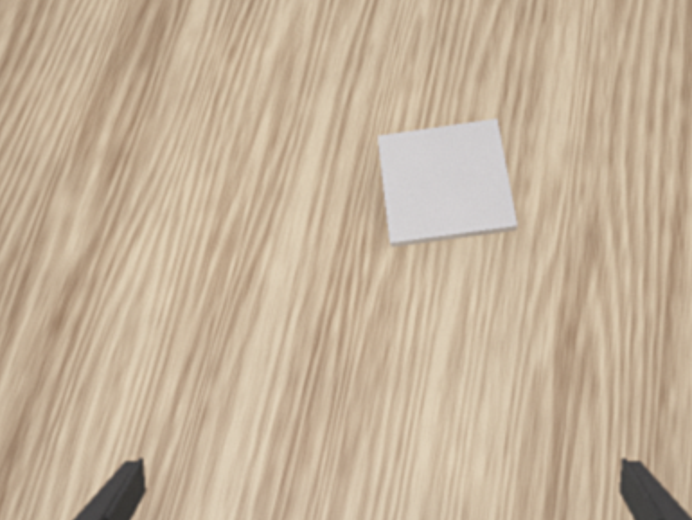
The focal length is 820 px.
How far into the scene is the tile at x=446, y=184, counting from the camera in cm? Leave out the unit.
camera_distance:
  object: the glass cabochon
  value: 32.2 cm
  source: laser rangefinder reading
39.4
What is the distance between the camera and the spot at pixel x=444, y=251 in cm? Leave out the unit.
38.5
